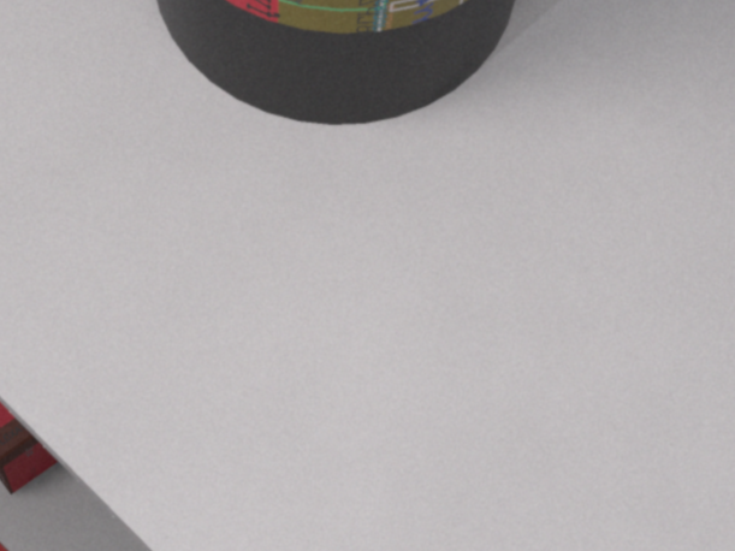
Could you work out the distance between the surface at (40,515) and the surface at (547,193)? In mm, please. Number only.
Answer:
267
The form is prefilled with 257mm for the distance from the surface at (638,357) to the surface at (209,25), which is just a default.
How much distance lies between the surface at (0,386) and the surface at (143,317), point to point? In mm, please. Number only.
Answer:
34
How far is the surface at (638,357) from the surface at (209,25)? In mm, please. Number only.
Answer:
118
